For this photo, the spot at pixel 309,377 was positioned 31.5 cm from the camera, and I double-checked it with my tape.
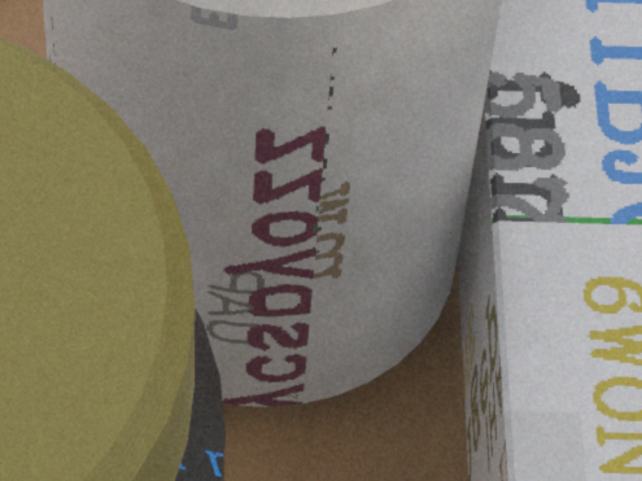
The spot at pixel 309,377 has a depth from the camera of 31.5 cm.
